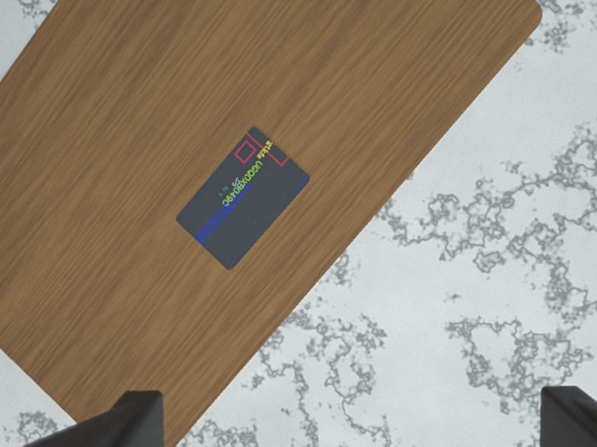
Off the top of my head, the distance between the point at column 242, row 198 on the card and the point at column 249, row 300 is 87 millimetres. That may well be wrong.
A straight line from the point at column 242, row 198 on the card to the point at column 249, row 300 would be 70 millimetres long.
